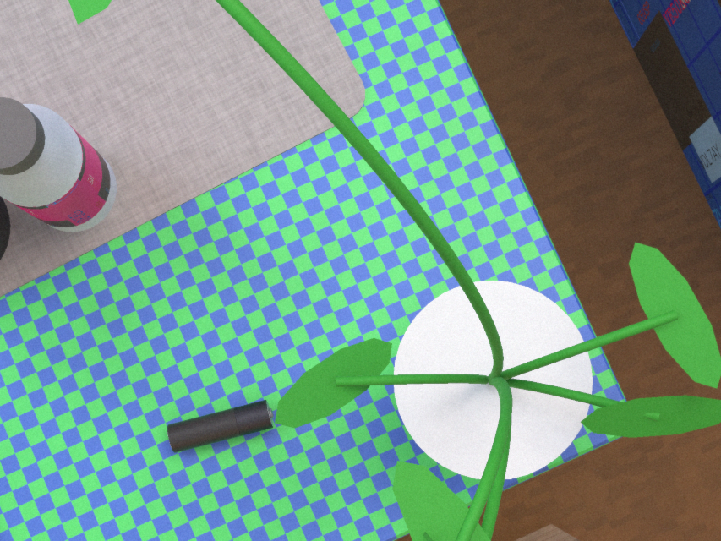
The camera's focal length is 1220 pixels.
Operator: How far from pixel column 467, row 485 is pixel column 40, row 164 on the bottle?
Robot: That's roughly 25.5 cm.
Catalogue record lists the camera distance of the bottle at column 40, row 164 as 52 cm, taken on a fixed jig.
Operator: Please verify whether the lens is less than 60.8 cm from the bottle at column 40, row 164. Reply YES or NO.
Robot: YES
